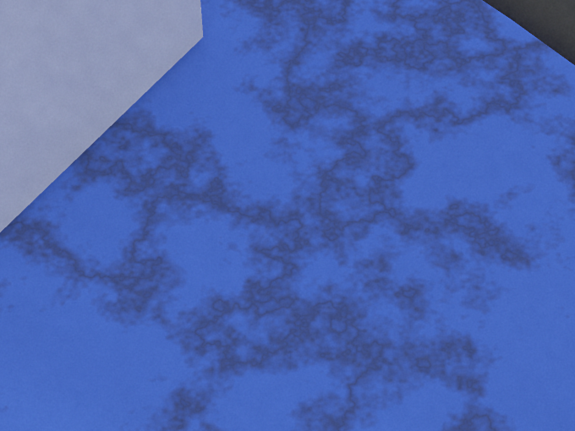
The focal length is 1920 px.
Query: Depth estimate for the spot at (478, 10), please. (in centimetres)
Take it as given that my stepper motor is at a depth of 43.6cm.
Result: approx. 63.8 centimeters
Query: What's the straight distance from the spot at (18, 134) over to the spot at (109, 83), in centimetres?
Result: approx. 4.2 centimeters
